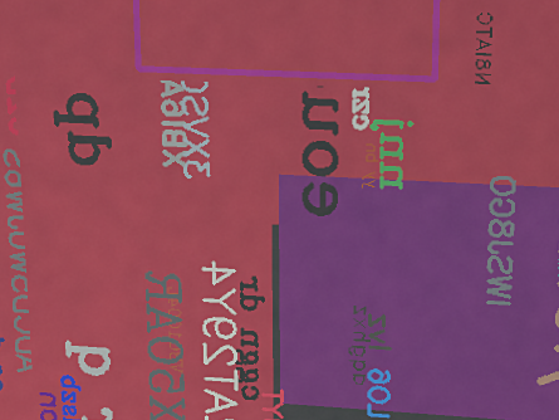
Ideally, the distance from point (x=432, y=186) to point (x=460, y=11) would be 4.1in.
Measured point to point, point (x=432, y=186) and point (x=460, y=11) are 1.5in apart.
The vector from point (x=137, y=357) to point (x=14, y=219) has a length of 1.7in.
